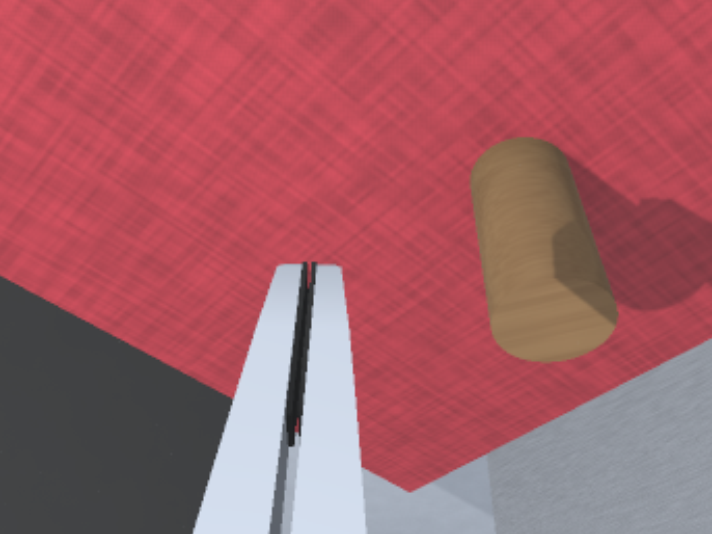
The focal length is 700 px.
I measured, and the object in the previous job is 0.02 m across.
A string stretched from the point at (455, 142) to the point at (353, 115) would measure 0.05 m.
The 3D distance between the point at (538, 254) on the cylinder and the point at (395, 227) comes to 0.11 m.
